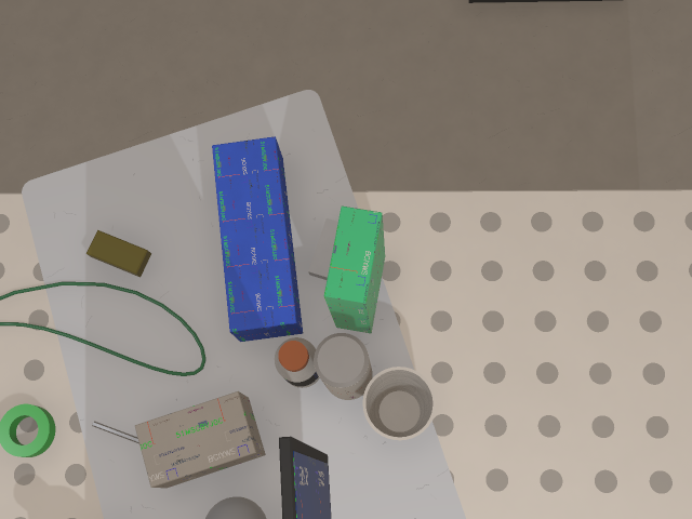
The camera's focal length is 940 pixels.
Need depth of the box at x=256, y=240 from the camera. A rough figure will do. 100 cm
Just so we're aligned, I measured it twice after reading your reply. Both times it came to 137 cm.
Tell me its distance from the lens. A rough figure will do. 137 cm
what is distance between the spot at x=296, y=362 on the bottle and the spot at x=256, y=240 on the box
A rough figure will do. 20 cm
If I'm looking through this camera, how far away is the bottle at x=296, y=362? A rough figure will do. 129 cm
